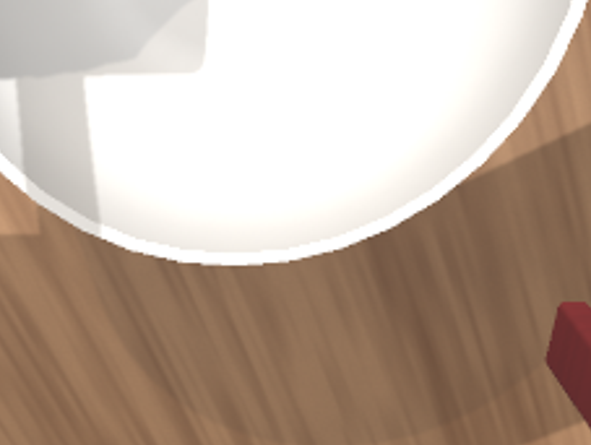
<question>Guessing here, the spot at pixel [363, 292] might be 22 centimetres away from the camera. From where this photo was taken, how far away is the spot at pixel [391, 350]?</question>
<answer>approximately 26.6 centimetres</answer>
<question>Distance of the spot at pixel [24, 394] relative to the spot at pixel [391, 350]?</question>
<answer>approximately 10.6 centimetres</answer>
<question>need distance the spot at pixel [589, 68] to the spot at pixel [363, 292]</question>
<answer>approximately 8 centimetres</answer>
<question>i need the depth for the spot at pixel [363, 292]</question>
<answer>approximately 25.6 centimetres</answer>
